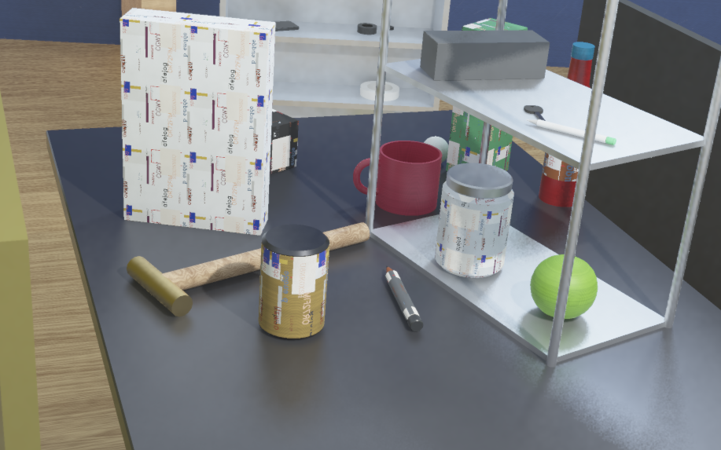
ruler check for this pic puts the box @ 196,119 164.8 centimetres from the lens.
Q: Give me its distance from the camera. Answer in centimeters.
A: 164.8 centimeters.
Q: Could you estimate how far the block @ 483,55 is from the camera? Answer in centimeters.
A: 157.7 centimeters.
